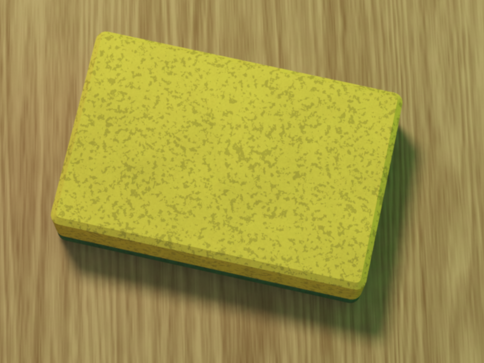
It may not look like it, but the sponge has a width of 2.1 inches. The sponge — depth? Approx. 16.1 inches.
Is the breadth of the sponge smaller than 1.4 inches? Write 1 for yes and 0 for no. 0
